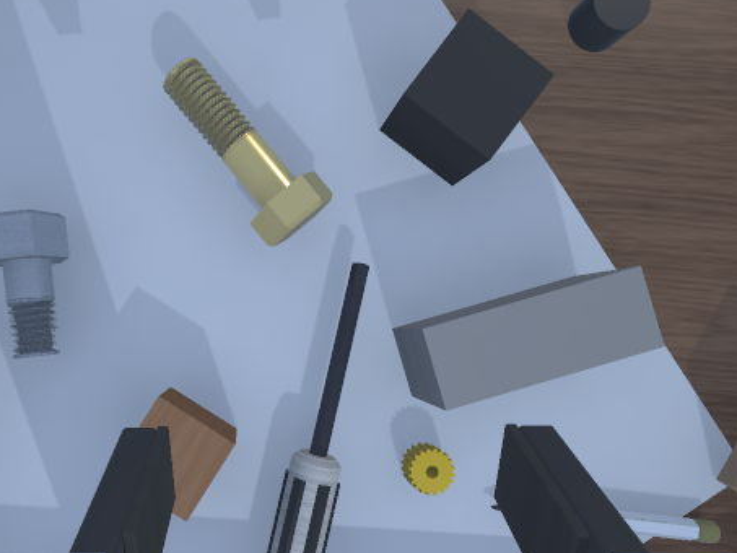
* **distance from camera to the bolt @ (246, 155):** 9.5 inches.
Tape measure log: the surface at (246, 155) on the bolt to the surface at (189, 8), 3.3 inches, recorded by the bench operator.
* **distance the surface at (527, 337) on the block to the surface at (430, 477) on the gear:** 3 inches.
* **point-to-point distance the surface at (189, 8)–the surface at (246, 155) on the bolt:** 3.3 inches.
